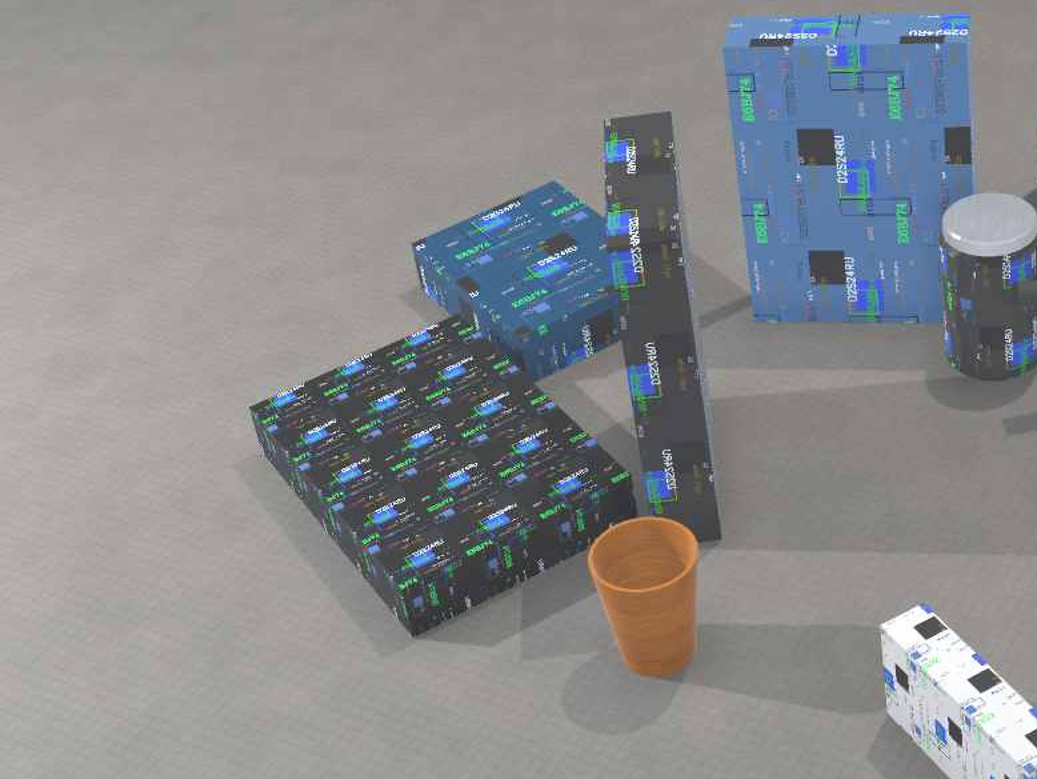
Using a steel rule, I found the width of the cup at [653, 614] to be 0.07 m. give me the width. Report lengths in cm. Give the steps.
True span ≈ 7.0 cm, as given
No estimate is needed, so the answer is 7.0 cm.
